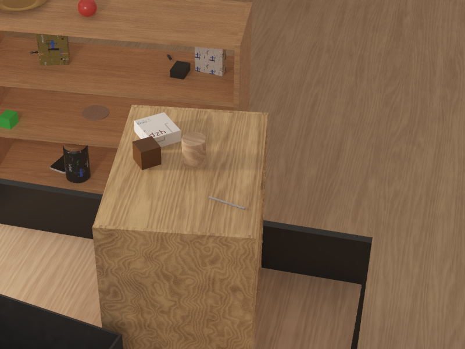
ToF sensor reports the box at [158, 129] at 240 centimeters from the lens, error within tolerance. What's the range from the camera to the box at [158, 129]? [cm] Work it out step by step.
Depth = 240.0 cm (as stated)
No estimate is needed, so the answer is 240.0 cm.
